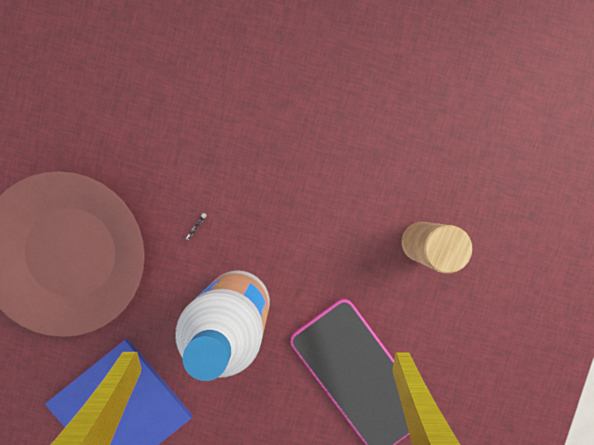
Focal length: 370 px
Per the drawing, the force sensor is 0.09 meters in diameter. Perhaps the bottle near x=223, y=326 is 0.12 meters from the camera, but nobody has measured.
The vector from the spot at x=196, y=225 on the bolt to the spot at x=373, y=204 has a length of 0.18 meters.
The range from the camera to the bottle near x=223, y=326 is 0.26 meters.
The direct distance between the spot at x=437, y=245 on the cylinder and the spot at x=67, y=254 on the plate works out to 0.36 meters.
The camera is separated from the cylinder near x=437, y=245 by 0.31 meters.
